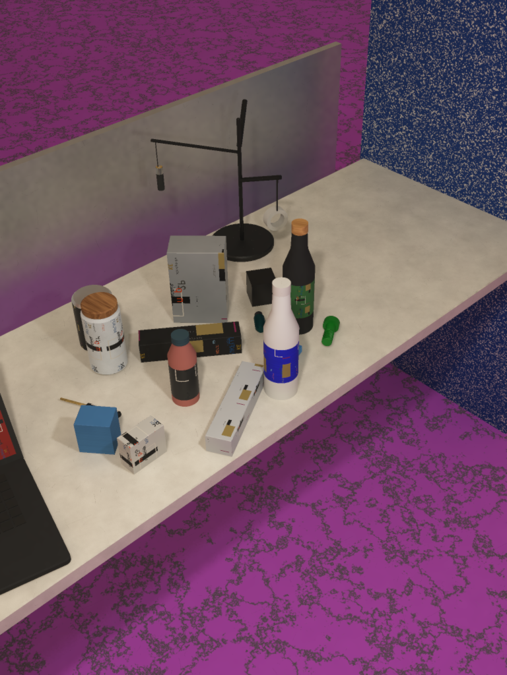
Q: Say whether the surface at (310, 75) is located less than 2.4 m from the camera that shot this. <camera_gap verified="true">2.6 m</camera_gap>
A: no
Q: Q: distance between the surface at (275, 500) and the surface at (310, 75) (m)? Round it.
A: 1.4
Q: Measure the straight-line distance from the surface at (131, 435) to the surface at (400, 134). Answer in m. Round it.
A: 1.4
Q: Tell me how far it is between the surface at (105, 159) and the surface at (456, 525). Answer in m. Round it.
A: 1.5
